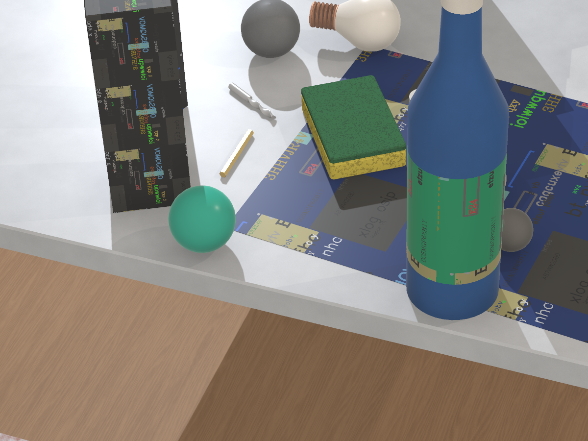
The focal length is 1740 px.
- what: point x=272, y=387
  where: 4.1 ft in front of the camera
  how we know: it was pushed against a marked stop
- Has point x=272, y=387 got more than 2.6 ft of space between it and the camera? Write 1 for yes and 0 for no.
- 1
